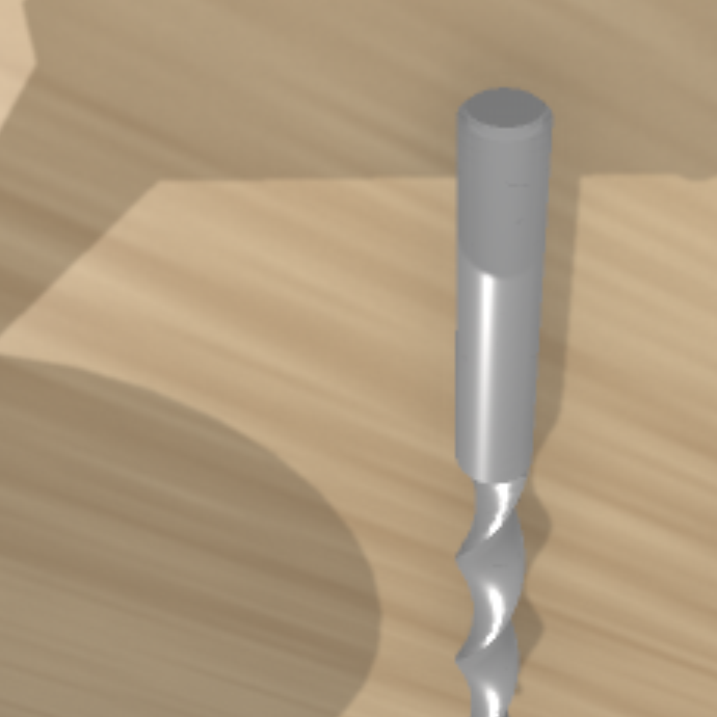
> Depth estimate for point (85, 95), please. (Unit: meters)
0.087
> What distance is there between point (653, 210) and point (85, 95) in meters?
0.049
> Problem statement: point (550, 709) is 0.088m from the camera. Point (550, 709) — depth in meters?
0.088
